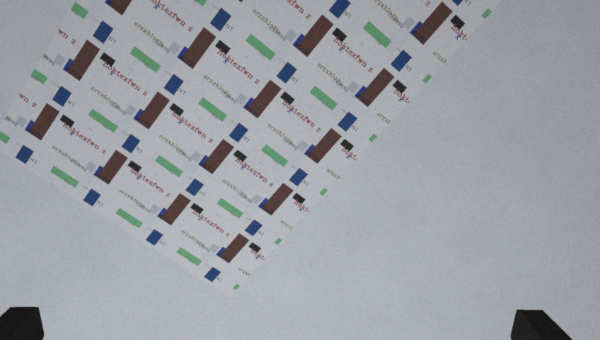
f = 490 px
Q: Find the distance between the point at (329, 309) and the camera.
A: 0.407 metres.
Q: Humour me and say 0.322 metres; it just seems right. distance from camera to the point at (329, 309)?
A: 0.407 metres.
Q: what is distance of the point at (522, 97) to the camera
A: 0.339 metres.
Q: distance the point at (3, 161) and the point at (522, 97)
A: 0.369 metres.
